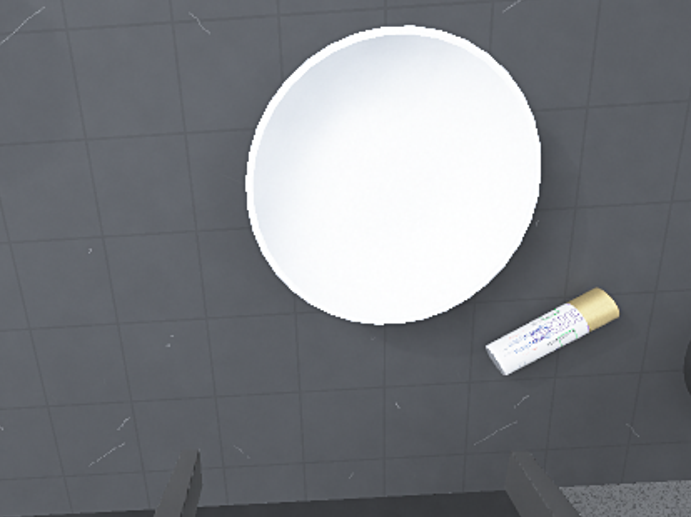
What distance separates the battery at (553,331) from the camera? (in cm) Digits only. 26
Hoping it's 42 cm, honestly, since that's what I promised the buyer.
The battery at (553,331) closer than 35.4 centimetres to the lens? Yes.
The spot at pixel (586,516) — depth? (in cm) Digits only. 112.6
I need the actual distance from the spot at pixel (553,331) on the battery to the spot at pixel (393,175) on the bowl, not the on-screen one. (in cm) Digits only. 11.8
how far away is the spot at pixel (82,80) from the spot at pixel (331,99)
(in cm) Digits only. 11.9
